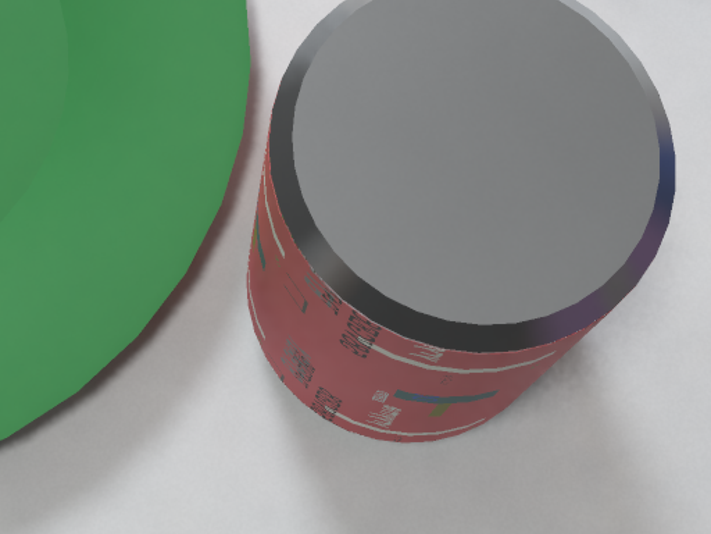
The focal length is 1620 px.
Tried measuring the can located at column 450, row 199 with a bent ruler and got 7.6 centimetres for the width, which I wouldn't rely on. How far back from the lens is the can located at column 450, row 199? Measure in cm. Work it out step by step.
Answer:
Actual size ≈ 7.2 cm
Edge pixels: (300, 45), (574, 342)
Size in pixels = √((574 − 300)² + (342 − 45)²) = 404 px
Depth = focal length × actual size / size in pixels = 1620 × 7.2 / 404 = 28.9 cm
